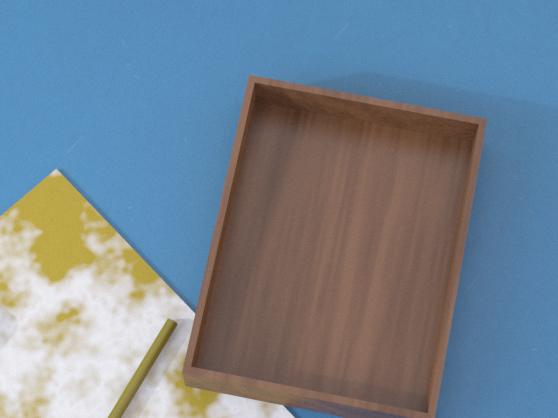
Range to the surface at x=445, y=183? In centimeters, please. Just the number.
91.3
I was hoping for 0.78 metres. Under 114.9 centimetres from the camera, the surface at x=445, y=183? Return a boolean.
true
